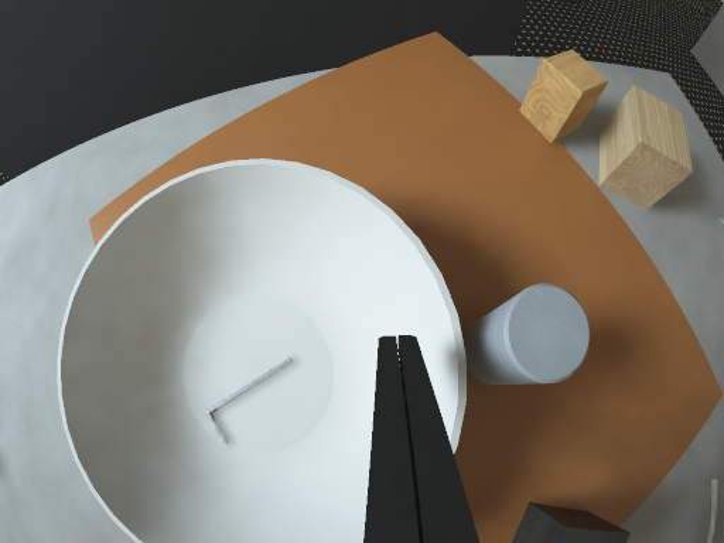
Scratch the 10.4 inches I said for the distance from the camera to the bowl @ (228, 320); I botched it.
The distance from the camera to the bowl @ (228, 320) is 6.8 inches.
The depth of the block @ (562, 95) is 6.7 inches.
